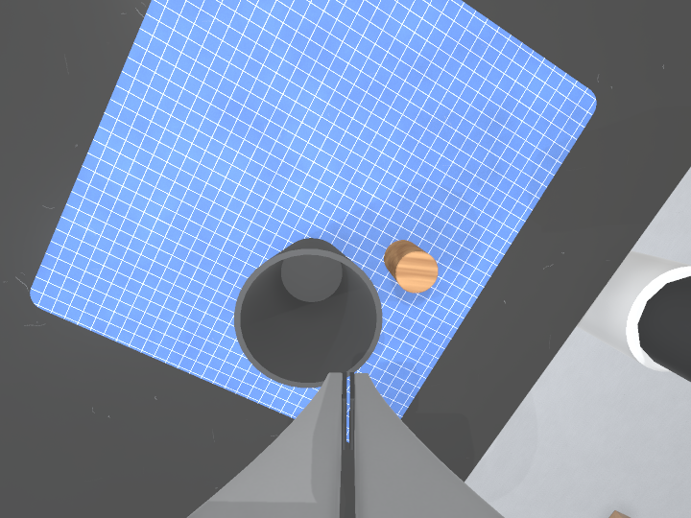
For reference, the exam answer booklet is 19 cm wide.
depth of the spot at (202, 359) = 30 cm
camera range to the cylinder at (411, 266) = 24.8 cm
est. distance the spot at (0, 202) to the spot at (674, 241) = 138.8 cm
